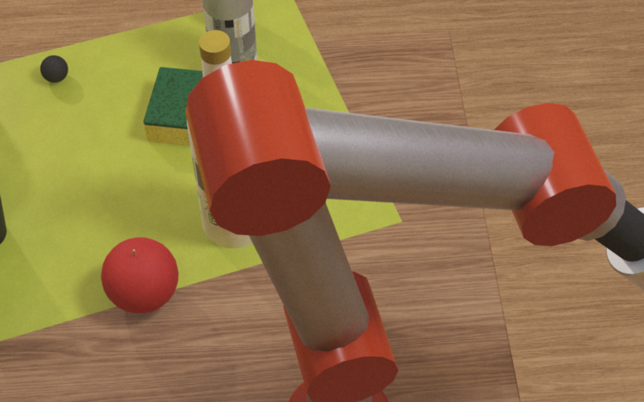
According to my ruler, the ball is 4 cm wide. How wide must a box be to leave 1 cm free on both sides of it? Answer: 6 cm
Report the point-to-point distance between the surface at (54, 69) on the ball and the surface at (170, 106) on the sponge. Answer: 20 cm
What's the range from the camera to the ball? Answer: 173 cm
